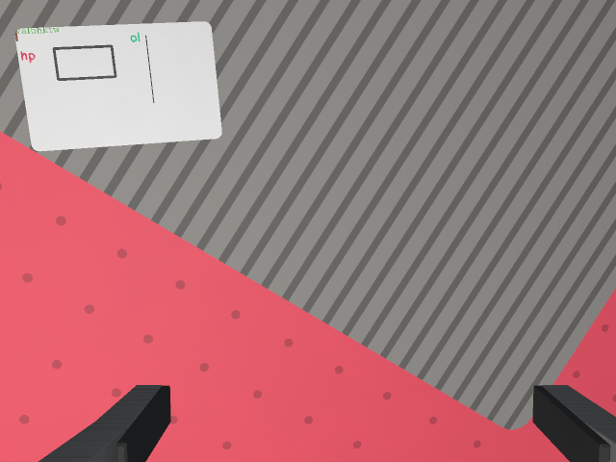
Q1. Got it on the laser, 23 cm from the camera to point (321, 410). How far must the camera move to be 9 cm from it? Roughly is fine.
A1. 14 cm.

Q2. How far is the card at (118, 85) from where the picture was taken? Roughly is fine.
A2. 20 cm.

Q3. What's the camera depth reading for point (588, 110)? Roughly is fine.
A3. 23 cm.

